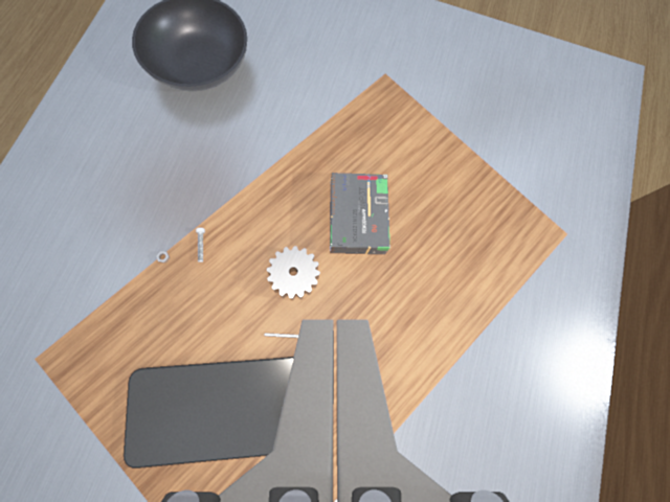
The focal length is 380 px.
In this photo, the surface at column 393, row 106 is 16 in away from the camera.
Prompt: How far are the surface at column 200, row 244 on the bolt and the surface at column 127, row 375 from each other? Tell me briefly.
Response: Straight line: 4.9 in.

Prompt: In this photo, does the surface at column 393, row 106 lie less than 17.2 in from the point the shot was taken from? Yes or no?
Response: yes

